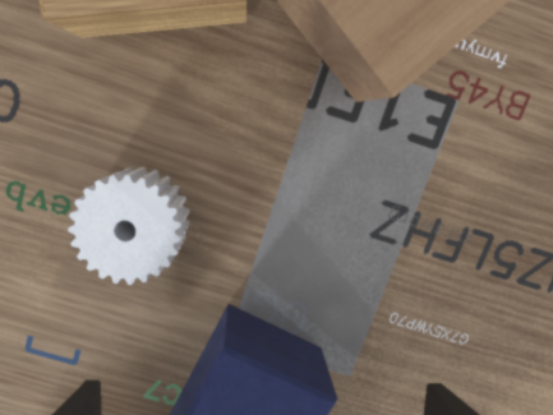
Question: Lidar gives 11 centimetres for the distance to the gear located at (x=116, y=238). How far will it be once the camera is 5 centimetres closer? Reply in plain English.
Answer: That would be 6 centimetres.

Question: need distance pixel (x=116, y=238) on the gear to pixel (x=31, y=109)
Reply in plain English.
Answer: The Euclidean distance from pixel (x=116, y=238) on the gear to pixel (x=31, y=109) measures 4.3 centimetres.

